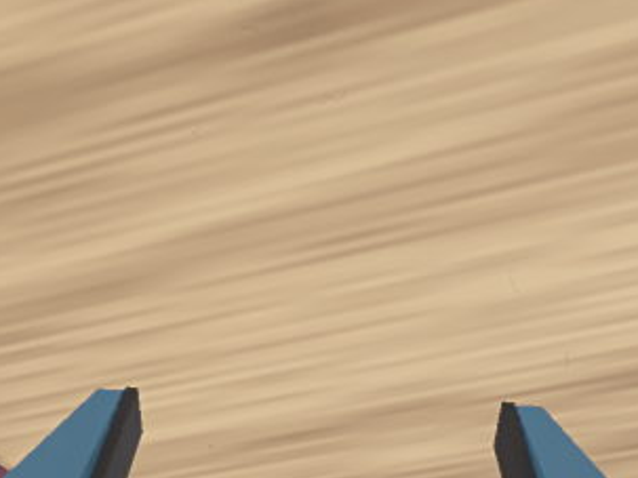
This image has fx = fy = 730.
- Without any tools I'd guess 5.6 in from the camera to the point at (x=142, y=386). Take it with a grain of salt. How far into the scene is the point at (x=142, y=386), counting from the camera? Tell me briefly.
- 7.3 in from the camera.
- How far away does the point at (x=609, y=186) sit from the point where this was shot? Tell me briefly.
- Approximately 6 in.
